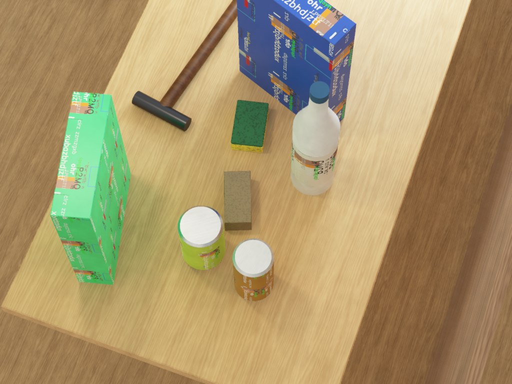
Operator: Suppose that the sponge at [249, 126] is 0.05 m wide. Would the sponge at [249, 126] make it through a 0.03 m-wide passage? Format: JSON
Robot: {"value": false}
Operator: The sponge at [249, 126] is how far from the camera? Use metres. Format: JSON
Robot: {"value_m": 1.77}
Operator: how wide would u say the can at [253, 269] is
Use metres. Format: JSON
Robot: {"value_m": 0.06}
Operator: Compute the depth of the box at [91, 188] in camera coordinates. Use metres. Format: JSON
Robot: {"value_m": 1.48}
